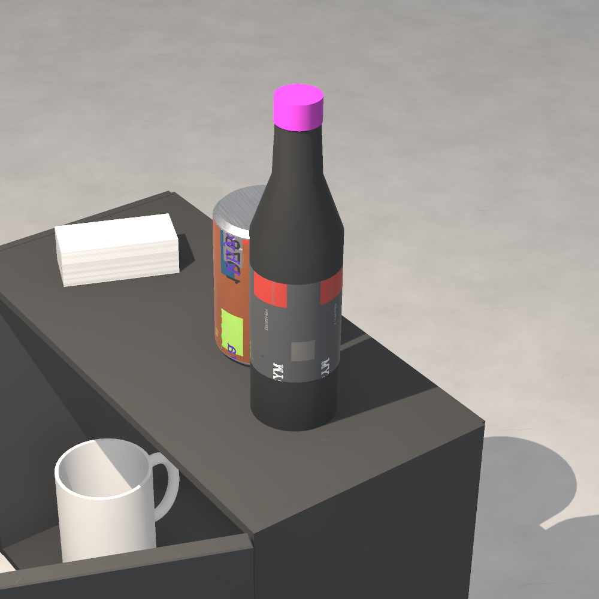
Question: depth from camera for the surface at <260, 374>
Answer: About 1.026 m.

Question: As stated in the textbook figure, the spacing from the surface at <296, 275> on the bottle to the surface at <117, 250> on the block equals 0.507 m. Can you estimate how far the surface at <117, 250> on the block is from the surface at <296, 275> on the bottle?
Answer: 0.507 m.

